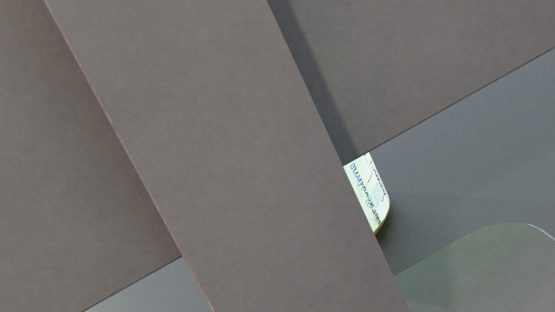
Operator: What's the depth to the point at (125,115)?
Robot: 0.358 m
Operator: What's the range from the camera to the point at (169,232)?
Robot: 0.402 m
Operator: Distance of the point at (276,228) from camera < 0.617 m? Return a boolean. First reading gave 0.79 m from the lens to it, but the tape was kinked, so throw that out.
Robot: True
